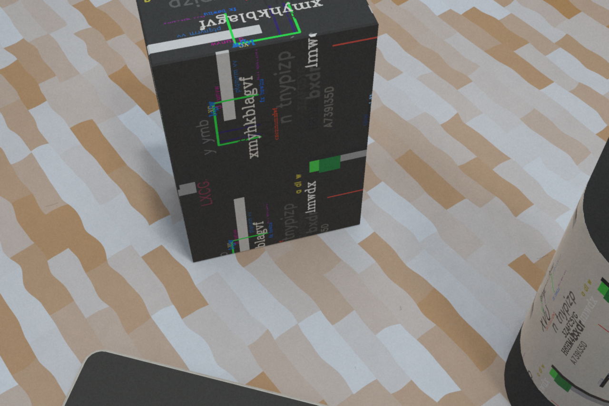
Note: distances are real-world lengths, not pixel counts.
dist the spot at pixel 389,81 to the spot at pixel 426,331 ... 7.8 in
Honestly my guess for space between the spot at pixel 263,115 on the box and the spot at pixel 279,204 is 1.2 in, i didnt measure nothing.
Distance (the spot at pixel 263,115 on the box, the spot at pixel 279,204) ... 2.9 in
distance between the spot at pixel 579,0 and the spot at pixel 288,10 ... 13.4 in
